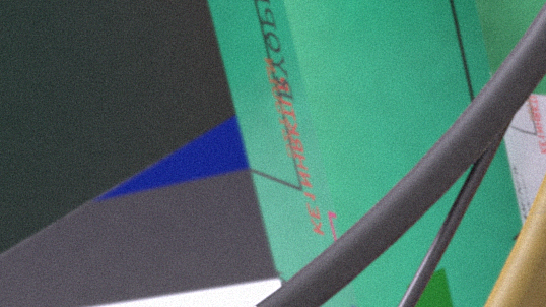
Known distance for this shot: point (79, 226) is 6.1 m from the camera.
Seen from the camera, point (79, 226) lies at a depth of 6.1 m.
